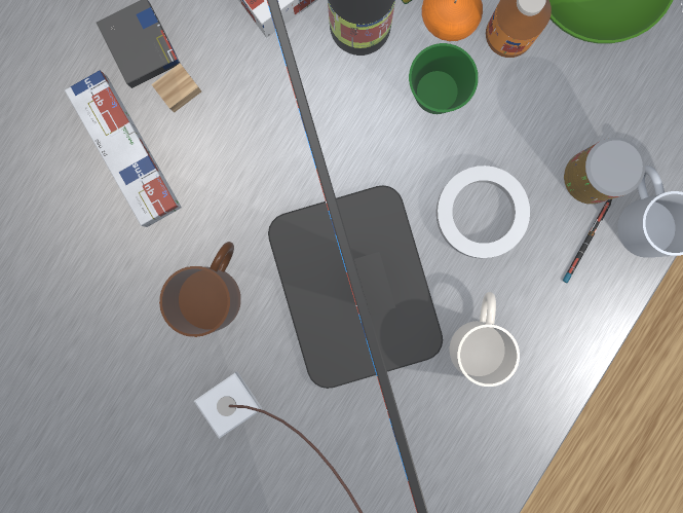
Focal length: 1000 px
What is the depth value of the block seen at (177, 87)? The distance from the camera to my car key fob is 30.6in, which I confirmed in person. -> 47.1in.
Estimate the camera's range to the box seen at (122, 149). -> 46.8in.
